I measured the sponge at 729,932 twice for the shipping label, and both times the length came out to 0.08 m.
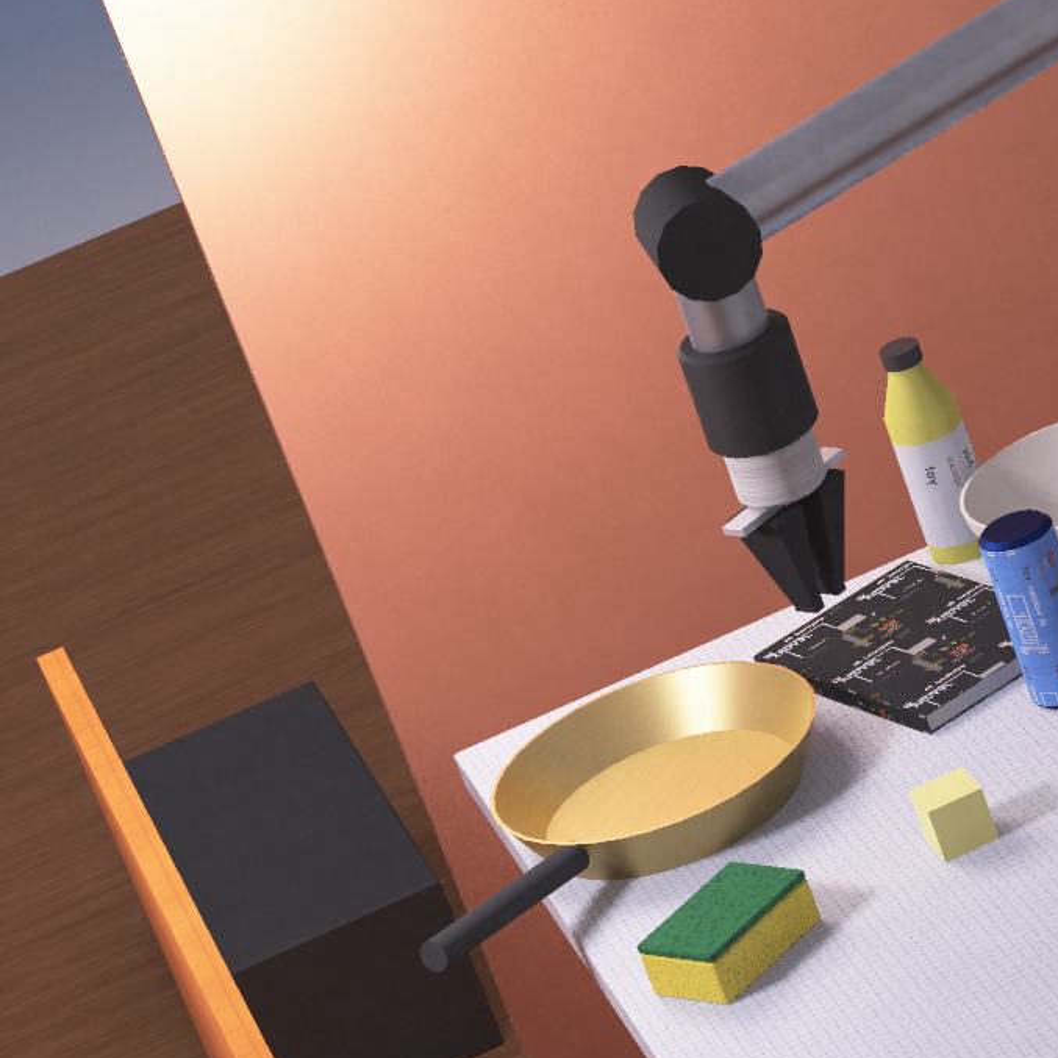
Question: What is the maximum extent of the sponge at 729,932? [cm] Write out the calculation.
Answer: Real span: about 8.0 cm (as stated)
There's nothing to calculate: the length is 8.0 cm.
